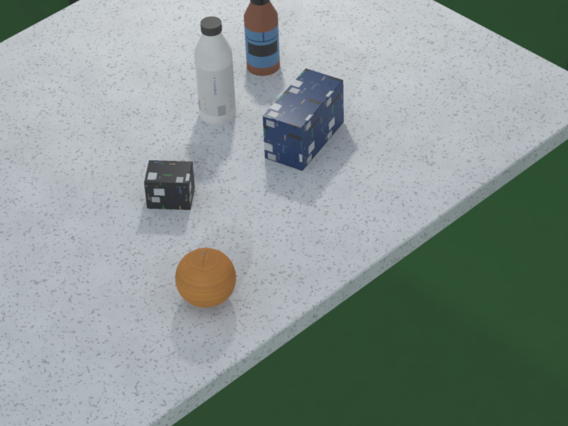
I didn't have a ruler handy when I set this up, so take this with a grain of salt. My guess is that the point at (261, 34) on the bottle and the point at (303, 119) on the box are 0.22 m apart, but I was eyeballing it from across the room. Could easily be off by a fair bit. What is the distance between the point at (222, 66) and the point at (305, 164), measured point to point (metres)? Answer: about 0.18 m
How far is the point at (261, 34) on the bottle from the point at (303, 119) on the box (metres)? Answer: about 0.21 m
